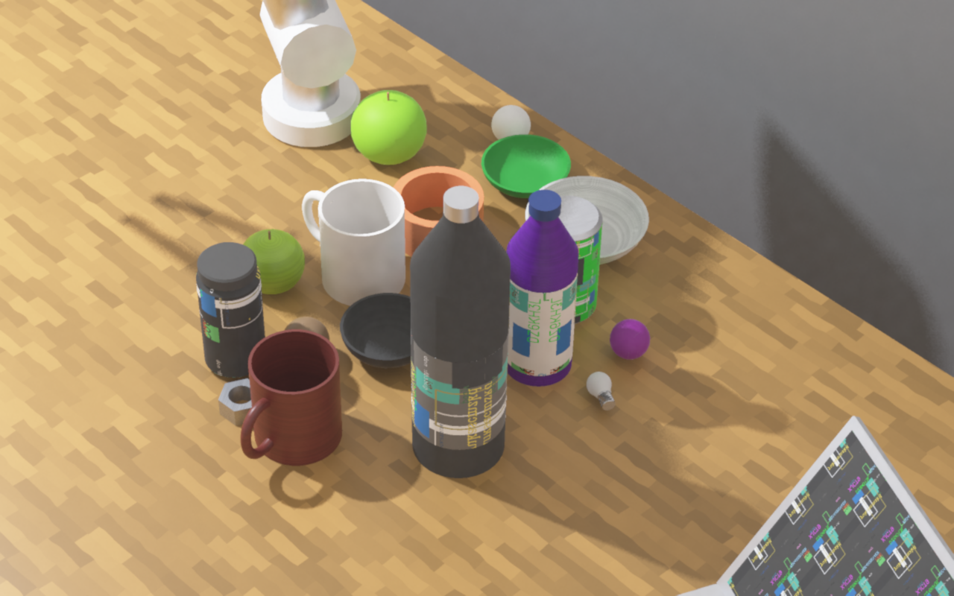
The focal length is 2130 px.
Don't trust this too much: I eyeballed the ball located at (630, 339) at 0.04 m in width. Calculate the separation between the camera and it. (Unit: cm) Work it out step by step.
Actual span ≈ 3.9 cm
Edge pixels: (610, 339), (649, 339)
Span in pixels = 649 - 610 = 39 px
Depth = focal length × actual span / span in pixels = 2130 × 3.9 / 39 = 213.0 cm
